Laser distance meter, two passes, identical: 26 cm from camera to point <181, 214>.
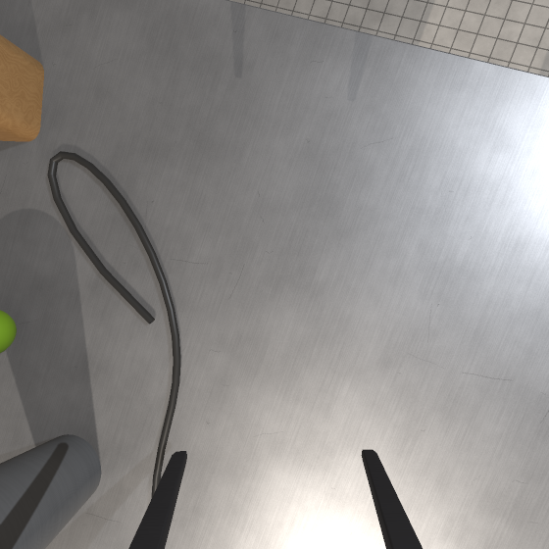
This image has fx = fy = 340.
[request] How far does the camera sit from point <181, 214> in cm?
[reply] 26 cm
